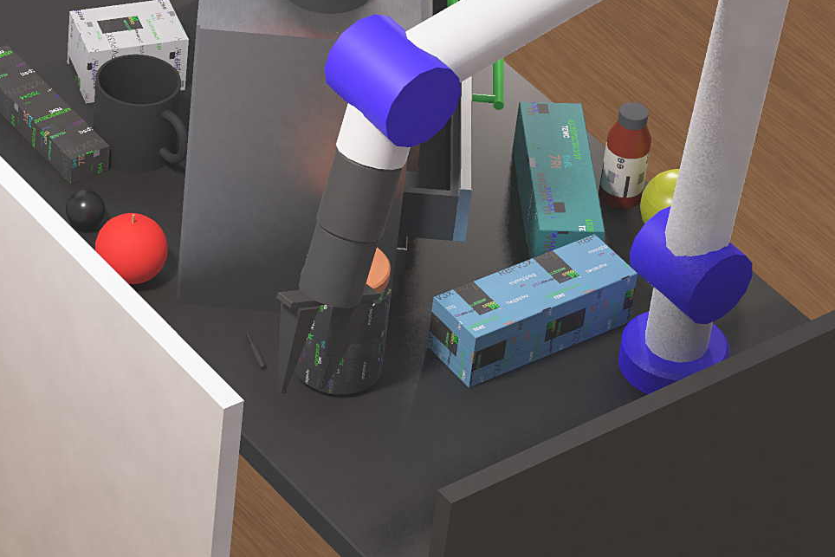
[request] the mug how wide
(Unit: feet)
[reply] 0.3
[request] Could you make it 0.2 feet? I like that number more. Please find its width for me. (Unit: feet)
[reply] 0.3
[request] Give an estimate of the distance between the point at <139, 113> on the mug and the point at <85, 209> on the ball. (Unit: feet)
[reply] 0.4
